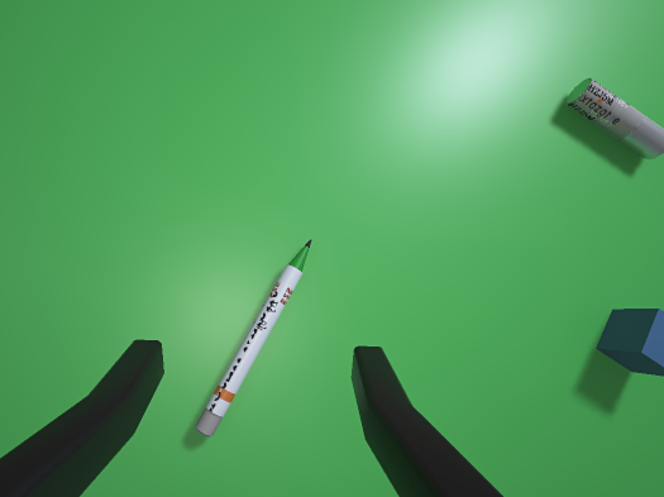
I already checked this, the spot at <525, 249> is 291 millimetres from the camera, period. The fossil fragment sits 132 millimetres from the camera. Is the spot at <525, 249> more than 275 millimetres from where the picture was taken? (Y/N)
Y
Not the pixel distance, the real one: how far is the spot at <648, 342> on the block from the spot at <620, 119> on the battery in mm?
147 millimetres
